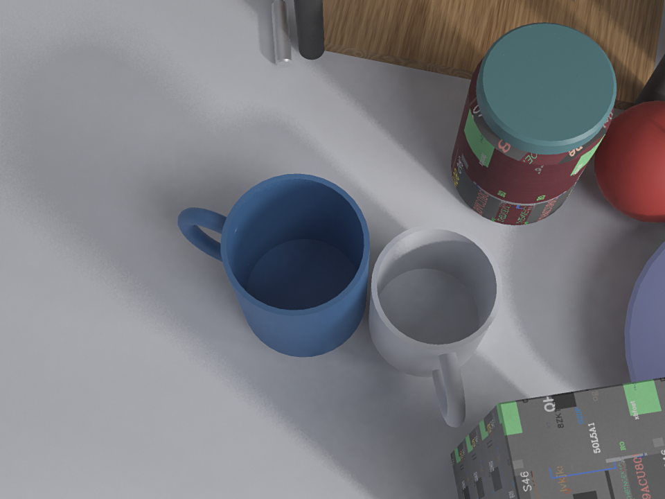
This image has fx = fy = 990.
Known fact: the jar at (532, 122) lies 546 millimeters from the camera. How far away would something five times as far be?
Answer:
2730 millimeters.
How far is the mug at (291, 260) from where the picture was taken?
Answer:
Approximately 659 millimeters.
